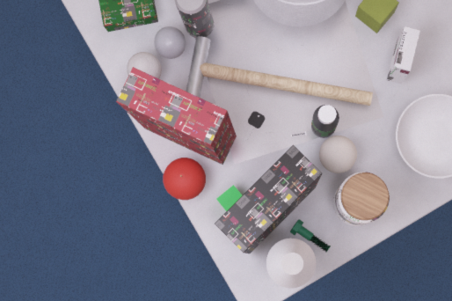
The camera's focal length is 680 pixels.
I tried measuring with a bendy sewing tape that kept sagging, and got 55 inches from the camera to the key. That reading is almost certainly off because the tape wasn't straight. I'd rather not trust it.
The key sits 48.6 inches from the camera.
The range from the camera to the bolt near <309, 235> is 47.4 inches.
